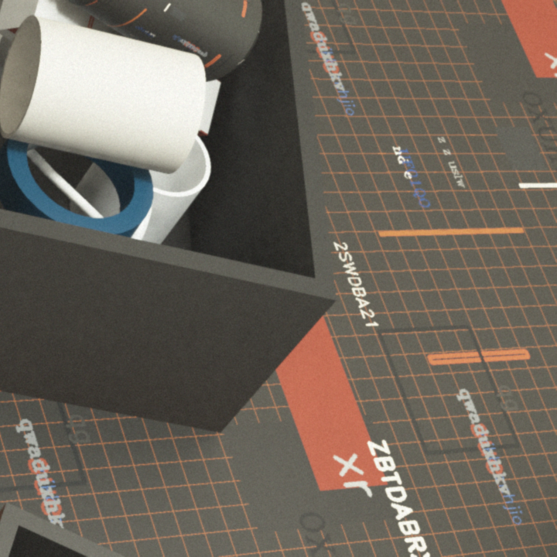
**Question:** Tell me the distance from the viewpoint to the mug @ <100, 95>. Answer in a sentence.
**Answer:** The mug @ <100, 95> has a depth from the camera of 1.44 m.

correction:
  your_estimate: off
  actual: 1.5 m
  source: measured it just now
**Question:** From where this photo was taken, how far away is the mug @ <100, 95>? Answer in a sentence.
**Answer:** The mug @ <100, 95> sits 1.5 m from the camera.

